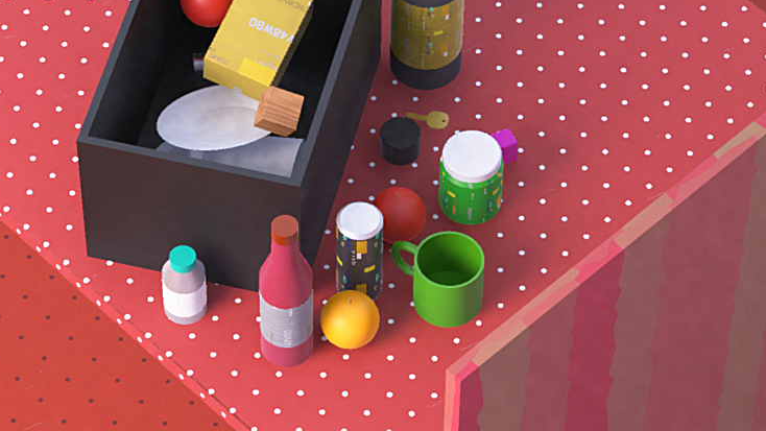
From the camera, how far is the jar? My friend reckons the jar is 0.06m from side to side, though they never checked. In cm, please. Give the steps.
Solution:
Real size ~ 7.3 cm
Opposite edges: (439, 176), (502, 178)
Size in the image = sqrt((502 - 439)**2 + (178 - 176)**2) = 63 px
Focal length ~ 3540 px
Depth = focal length * real size / size in the image = 3540 * 7.3 / 63 = 410.2 cm
